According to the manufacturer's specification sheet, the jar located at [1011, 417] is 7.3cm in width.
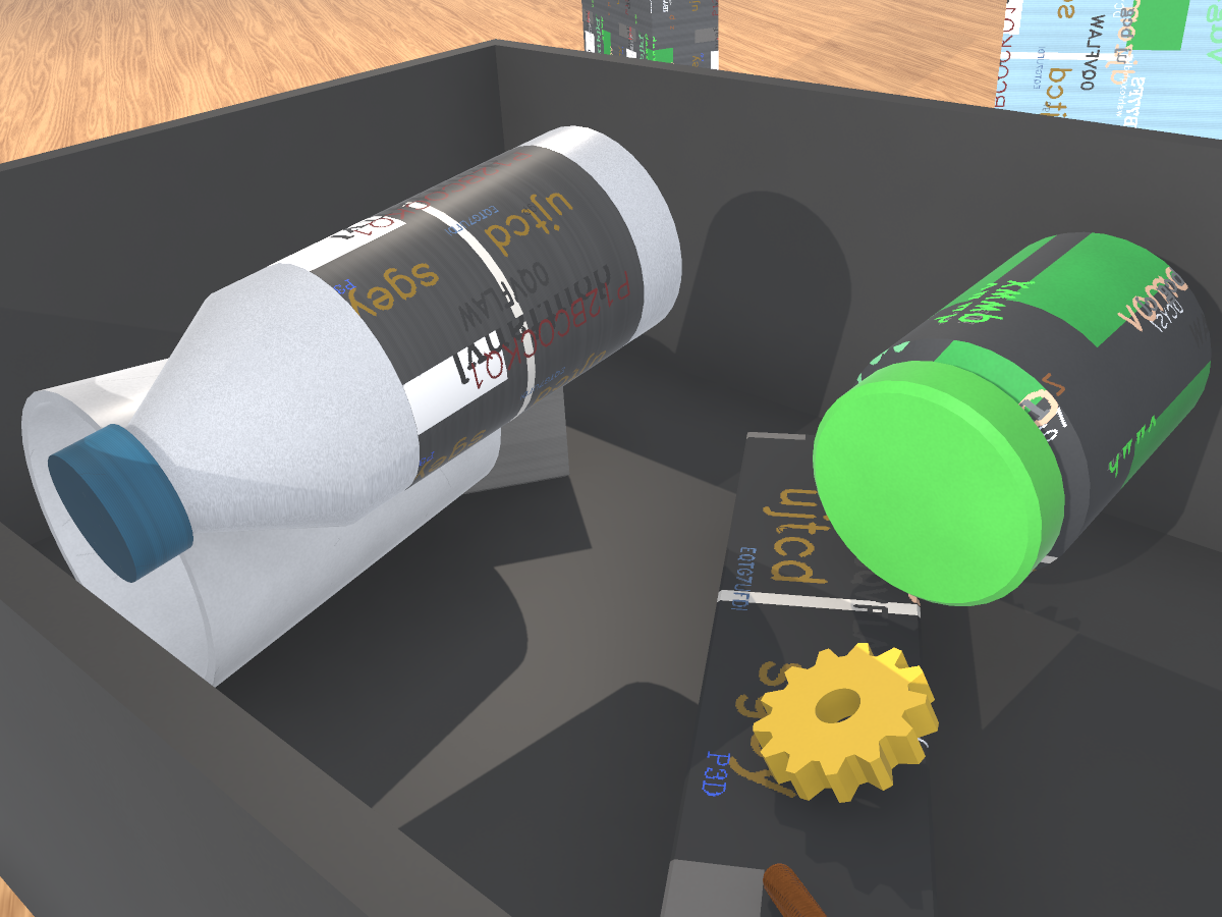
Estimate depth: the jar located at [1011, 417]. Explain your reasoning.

Physical size ~ 7.3 cm (from the question)
Edge pixels: (923, 322), (1106, 505)
Size in pixels = sqrt((1106 - 923)**2 + (505 - 322)**2) = 259 px
Focal length ~ 1170 px
Depth = focal length * physical size / size in pixels = 1170 * 7.3 / 259 = 33.0 cm
